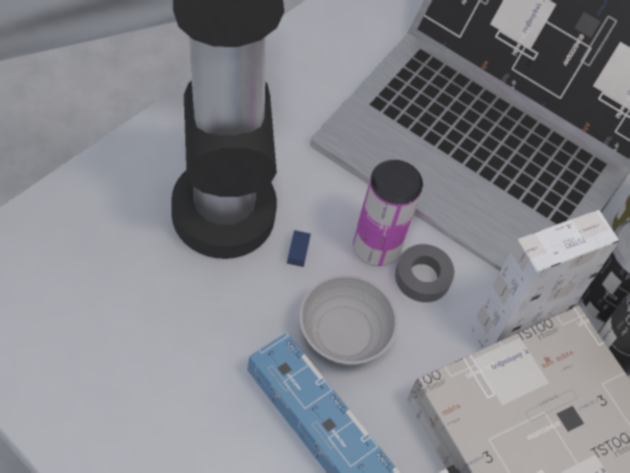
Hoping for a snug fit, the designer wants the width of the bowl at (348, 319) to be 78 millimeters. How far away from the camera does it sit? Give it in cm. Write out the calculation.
Real span ≈ 10.0 cm
Endpoints: (299, 320), (397, 320)
Apparent span = 397 − 299 = 98 px
Focal length ≈ 1100 px
Depth = focal length × real span / apparent span = 1100 × 10.0 / 98 = 112.2 cm
